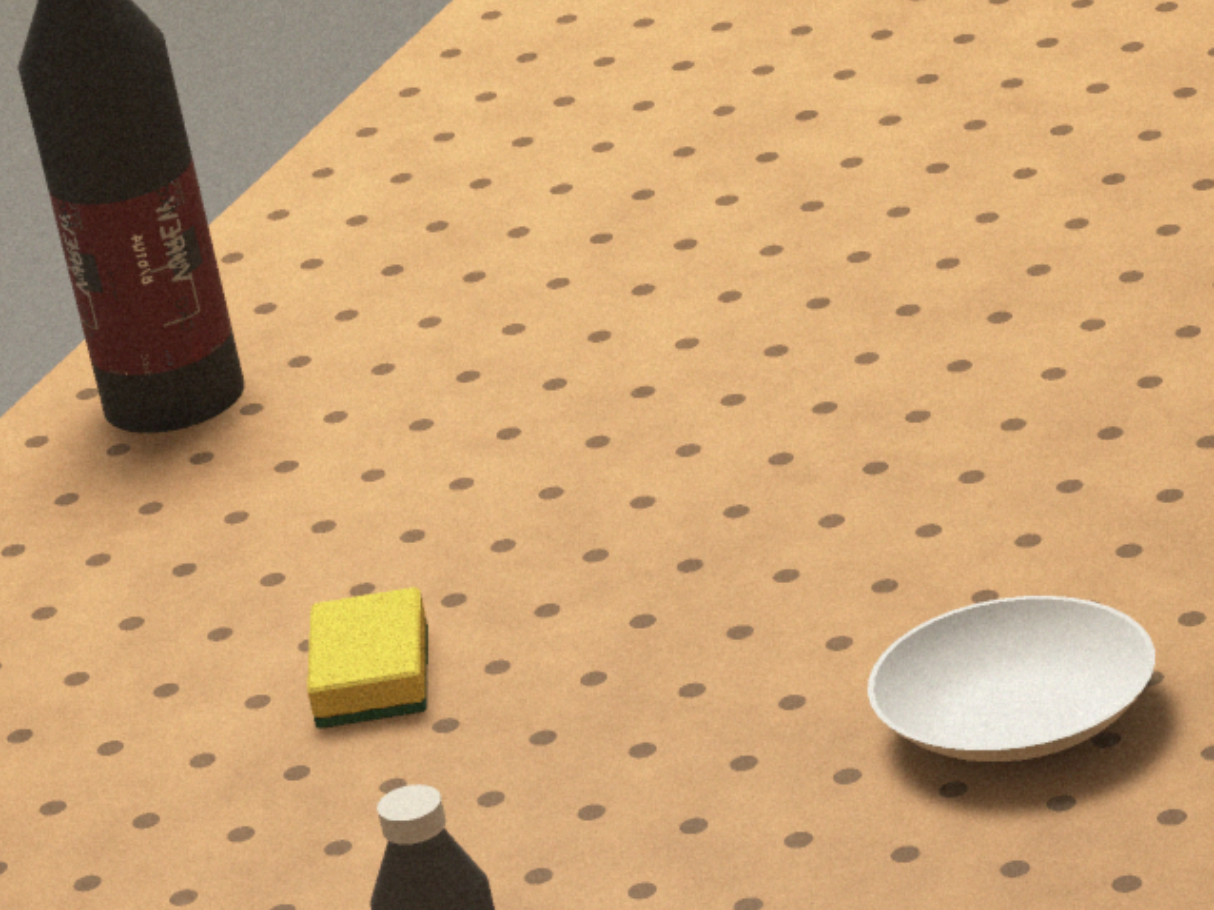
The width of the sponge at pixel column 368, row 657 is 0.06 metres.
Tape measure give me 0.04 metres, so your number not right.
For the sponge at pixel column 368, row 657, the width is 0.04 metres.
